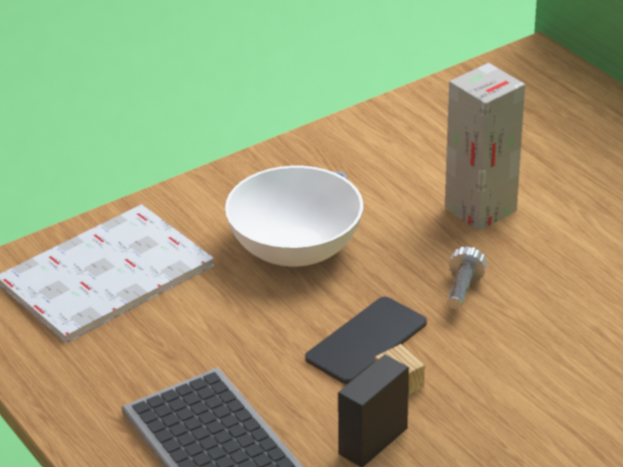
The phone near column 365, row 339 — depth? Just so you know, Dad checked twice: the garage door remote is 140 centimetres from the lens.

217 centimetres

